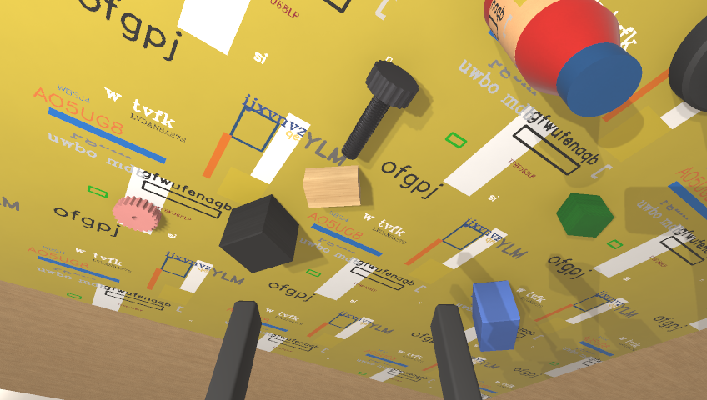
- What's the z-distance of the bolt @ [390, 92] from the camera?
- About 0.257m from the camera.
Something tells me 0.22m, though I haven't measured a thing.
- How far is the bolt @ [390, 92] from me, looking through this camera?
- 0.257m or so.
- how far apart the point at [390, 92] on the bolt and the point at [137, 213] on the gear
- Roughly 0.311m in a straight line.
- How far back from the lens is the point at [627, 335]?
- 0.604m from the camera.
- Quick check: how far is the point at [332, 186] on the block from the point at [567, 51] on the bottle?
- That's roughly 0.219m.
